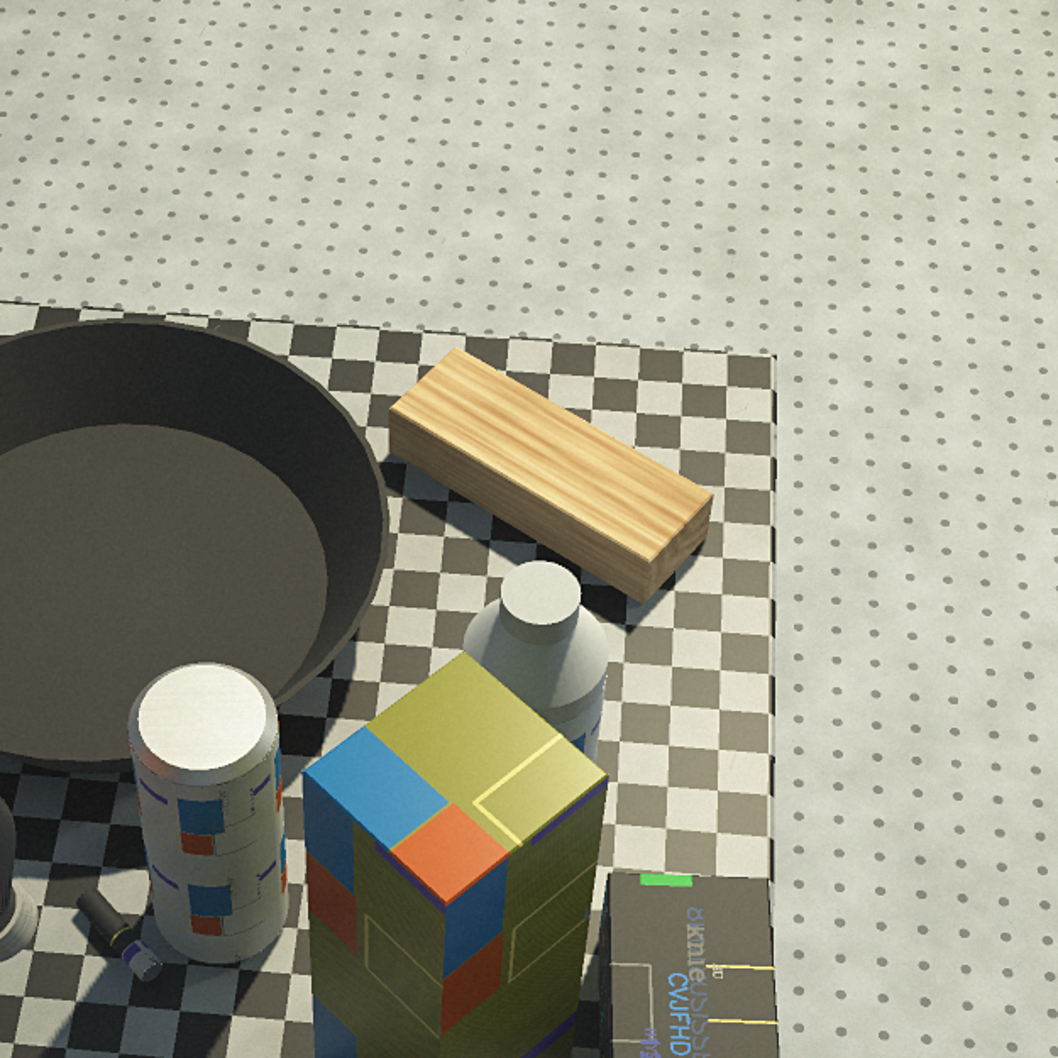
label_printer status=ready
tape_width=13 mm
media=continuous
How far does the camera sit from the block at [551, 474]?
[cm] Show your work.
Real size ≈ 5.6 cm
Opposite edges: (515, 527), (580, 418)
Size in pixels = √((580 − 515)² + (527 − 418)²) = 127 px
Focal length ≈ 2450 px
Distance from the camera = focal length × real size / size in pixels = 2450 × 5.6 / 127 = 108.0 cm
